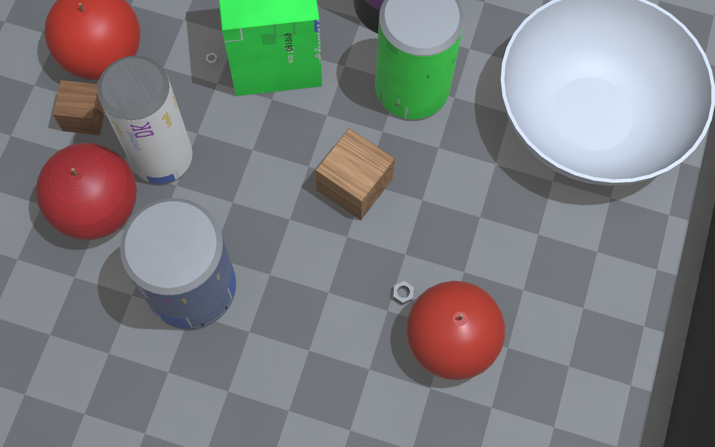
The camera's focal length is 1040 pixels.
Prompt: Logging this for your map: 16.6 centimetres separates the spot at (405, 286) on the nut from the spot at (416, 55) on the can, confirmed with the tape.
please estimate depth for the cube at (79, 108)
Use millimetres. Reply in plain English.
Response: The cube at (79, 108) is at a depth of 765 mm.

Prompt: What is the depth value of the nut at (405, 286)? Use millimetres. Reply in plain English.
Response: Measured from the camera, the nut at (405, 286) is 746 mm away.

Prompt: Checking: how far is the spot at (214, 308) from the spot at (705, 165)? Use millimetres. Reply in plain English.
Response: The spot at (214, 308) and the spot at (705, 165) are 951 mm apart.

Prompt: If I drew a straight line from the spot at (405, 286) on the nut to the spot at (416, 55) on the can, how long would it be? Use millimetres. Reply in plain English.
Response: The spot at (405, 286) on the nut and the spot at (416, 55) on the can are 166 mm apart.

